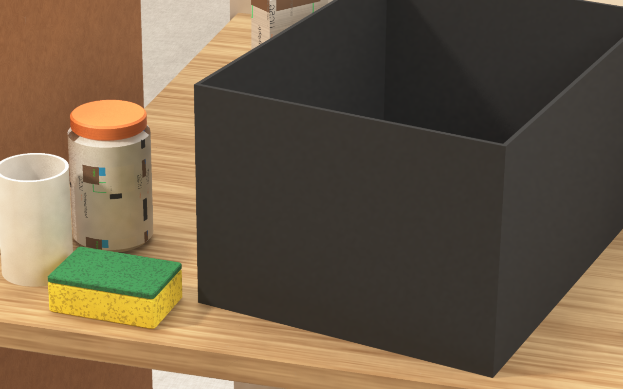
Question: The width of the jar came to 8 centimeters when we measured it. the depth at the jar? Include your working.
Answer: Real size ≈ 8.0 cm (given)
Endpoints: (69, 177), (151, 174)
Size in the image = √((151 − 69)² + (177 − 174)²) = 82 px
Focal length ≈ 1840 px
Depth = focal length × real size / size in the image = 1840 × 8.0 / 82 = 179.5 cm
